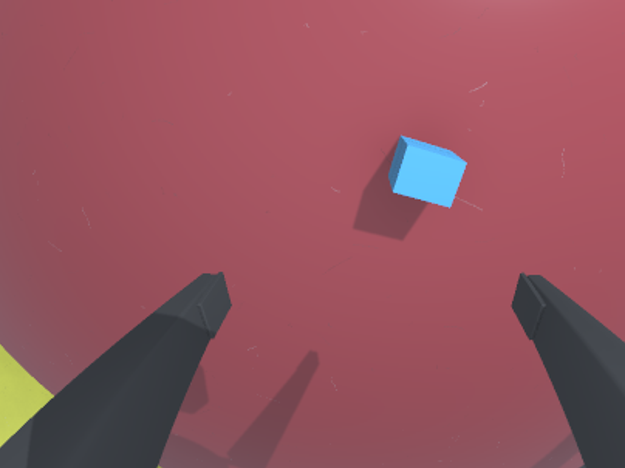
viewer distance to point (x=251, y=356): 25.9 cm.
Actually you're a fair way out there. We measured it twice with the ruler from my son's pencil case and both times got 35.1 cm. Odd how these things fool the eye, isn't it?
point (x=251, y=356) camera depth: 35.1 cm.
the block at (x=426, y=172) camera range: 19.8 cm.
